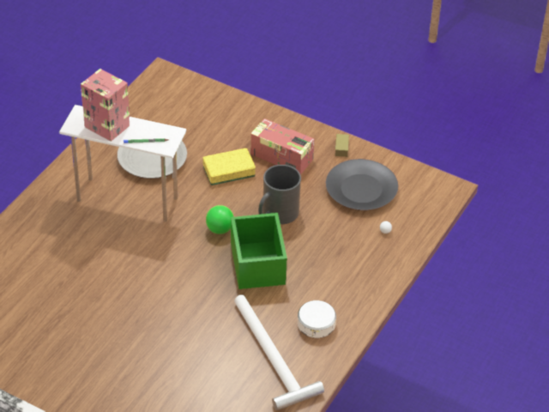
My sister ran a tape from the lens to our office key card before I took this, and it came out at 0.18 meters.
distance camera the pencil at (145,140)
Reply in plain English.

Maybe 3.41 meters.

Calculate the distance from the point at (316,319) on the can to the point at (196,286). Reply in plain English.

I'd say 0.3 meters.

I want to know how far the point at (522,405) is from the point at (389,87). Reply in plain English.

Around 1.35 meters, point to point.

